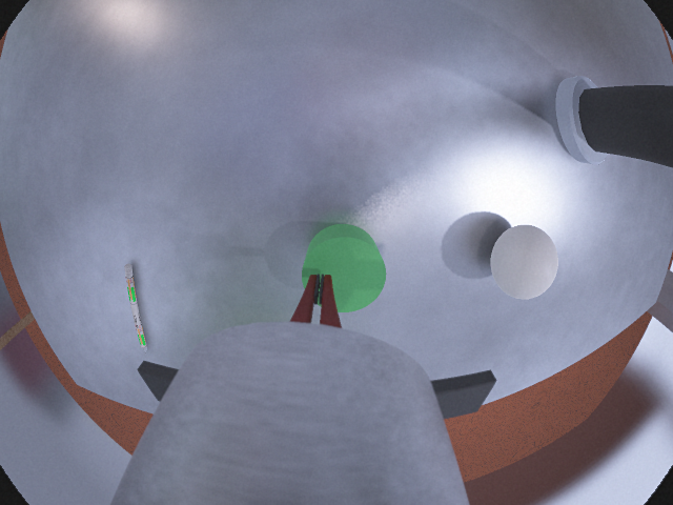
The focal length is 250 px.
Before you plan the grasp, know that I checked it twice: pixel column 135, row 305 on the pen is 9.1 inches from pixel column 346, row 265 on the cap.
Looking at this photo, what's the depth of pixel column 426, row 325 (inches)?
8.4
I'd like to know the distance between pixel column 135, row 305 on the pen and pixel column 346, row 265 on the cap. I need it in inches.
9.1
